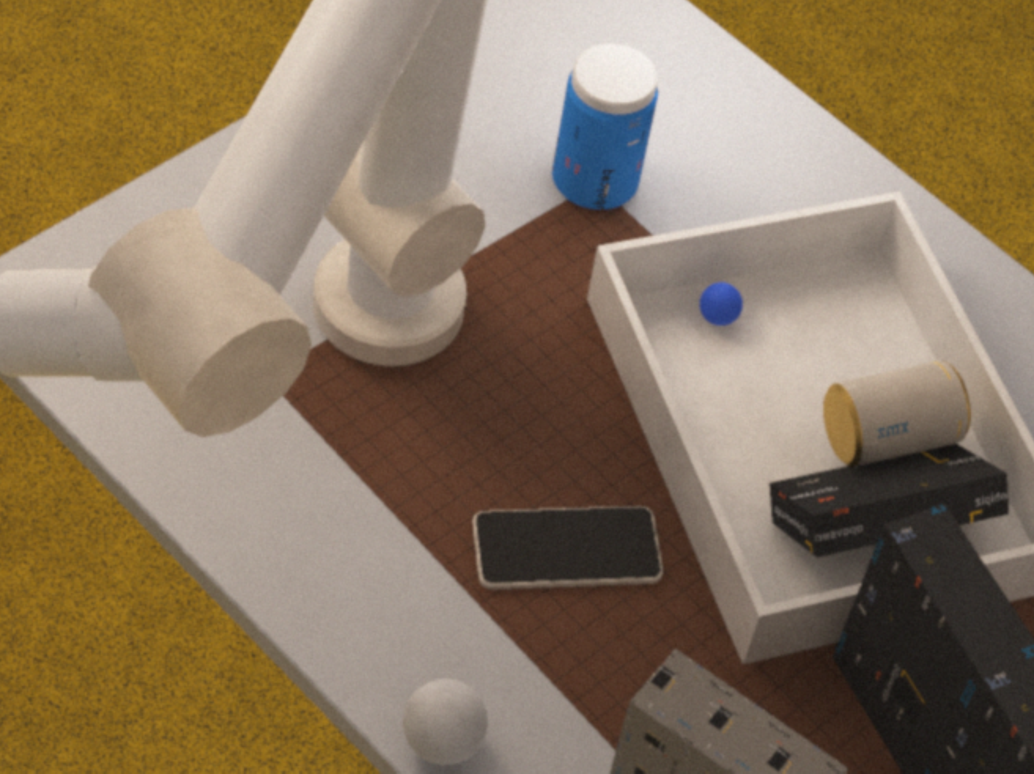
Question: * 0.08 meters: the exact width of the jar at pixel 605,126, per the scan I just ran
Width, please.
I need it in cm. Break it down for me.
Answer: Actual span ≈ 8.0 cm (from the question)
So the width is 8.0 cm.
